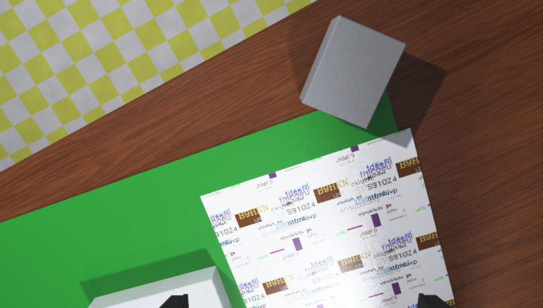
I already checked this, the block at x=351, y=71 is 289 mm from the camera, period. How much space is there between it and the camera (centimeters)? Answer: 28.9 cm
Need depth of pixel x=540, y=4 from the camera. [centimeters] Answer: 31.8 cm
